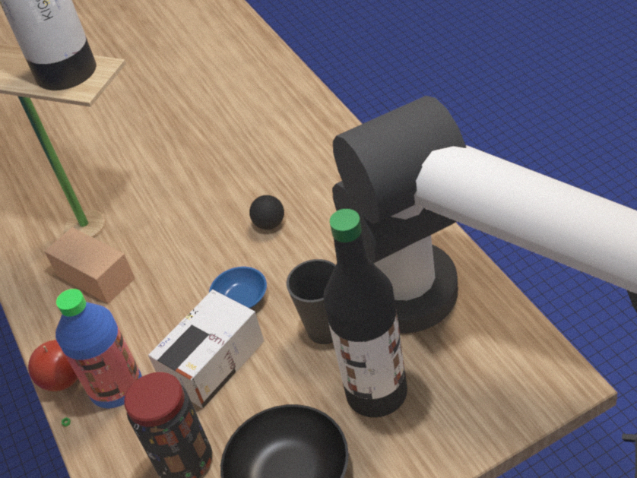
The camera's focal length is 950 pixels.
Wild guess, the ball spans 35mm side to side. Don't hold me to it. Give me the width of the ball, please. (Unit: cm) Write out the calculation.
Depth ≈ 133.9 cm
Opposite edges: (249, 212), (283, 212)
Size in pixels = 283 - 249 = 34 px
True size = depth * size in pixels / focal length = 133.9 * 34 / 950 = 4.8 cm
